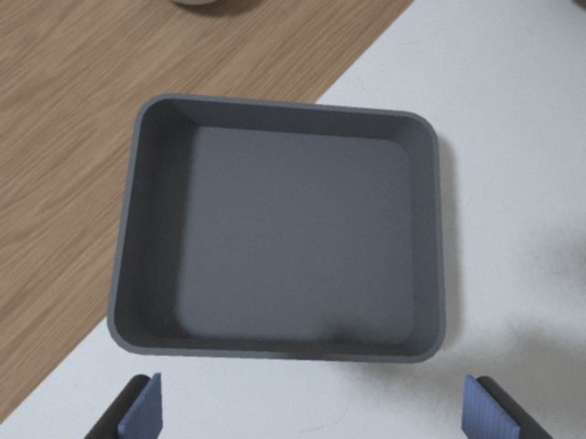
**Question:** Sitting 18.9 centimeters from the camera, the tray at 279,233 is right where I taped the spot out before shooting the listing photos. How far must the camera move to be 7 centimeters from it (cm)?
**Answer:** 11.9 centimeters

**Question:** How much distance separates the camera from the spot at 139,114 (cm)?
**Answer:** about 16.6 centimeters

